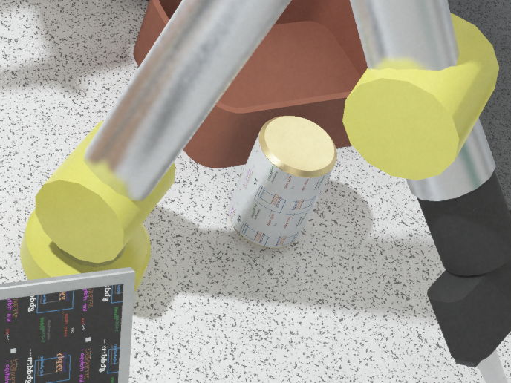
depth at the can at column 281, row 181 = 4ft
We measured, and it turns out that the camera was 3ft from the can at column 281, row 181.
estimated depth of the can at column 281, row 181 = 3ft
